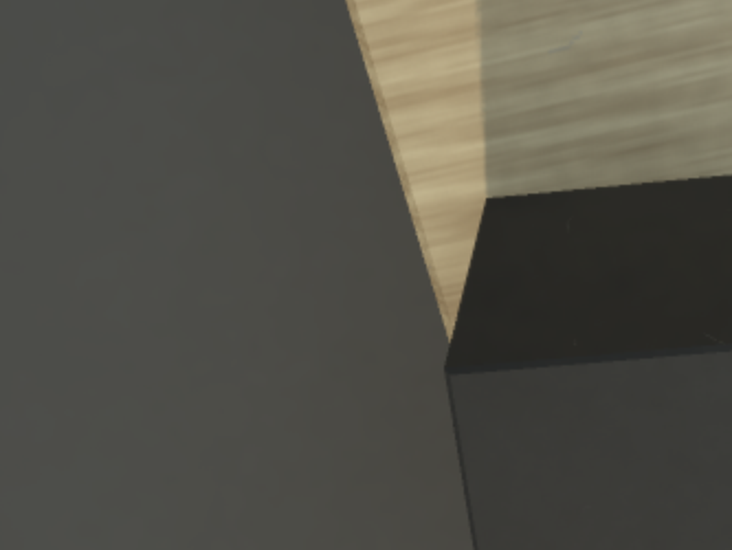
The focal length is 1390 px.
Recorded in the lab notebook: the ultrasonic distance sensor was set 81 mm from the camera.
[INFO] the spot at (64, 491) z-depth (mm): 1086
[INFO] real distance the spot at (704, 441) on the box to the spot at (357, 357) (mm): 815
